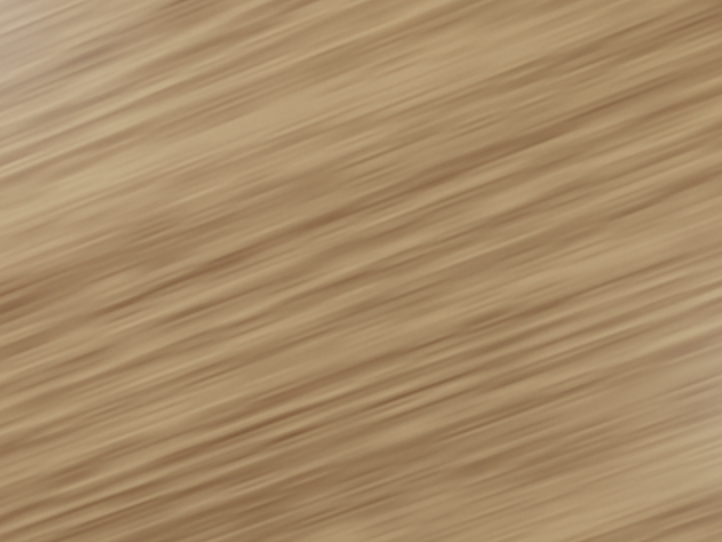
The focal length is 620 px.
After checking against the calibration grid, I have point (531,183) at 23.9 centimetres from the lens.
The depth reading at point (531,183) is 23.9 centimetres.
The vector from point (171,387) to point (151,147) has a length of 9.4 centimetres.
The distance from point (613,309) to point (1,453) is 24.7 centimetres.
